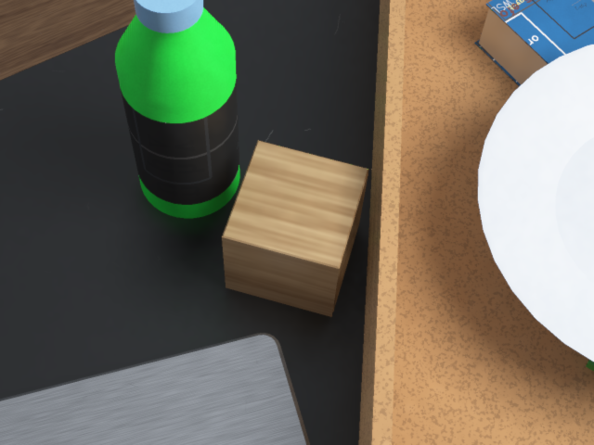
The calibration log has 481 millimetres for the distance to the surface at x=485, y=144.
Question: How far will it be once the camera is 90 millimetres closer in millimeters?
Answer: That comes to 391 millimetres.

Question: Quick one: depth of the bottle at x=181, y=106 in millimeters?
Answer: The camera is 430 millimetres from the bottle at x=181, y=106.

